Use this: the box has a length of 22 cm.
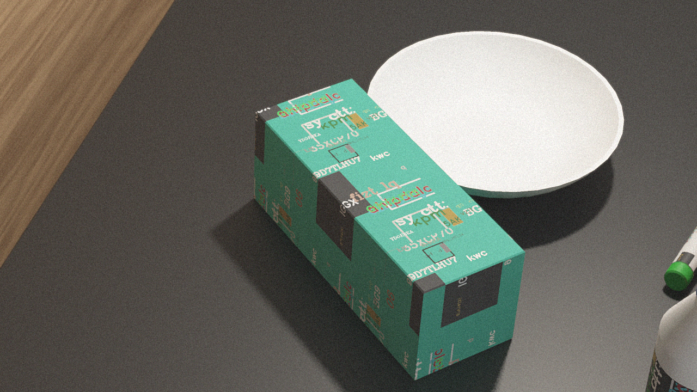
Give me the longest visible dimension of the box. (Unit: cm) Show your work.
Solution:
True span = 22.0 cm (from the question)
So the length is 22.0 cm.
